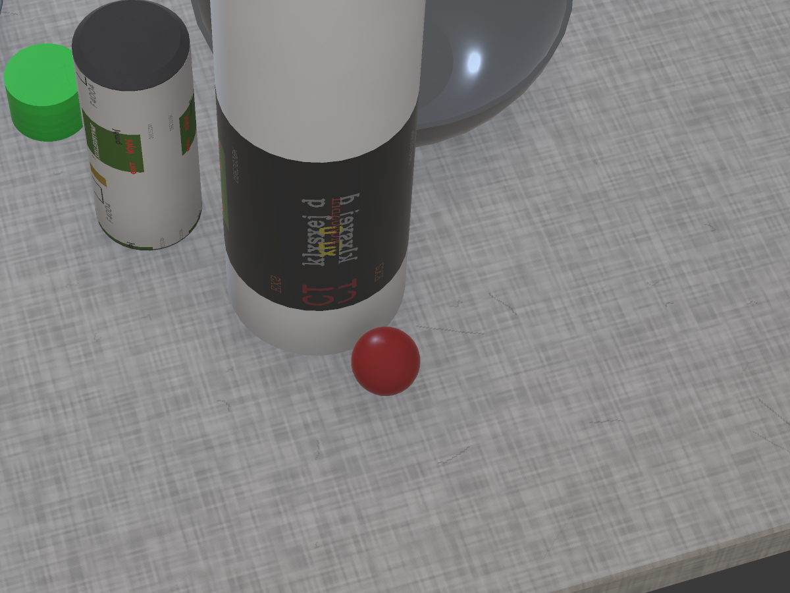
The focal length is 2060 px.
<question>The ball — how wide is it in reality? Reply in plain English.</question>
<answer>Looks like 3.2 centimeters.</answer>
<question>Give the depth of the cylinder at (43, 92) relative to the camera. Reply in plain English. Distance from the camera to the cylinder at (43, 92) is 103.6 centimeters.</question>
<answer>The depth is 103.6 centimeters.</answer>
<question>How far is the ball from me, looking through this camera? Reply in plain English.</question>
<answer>It's 95.5 centimeters away.</answer>
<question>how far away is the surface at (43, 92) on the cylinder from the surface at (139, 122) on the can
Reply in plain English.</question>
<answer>Straight line: 12.4 centimeters.</answer>
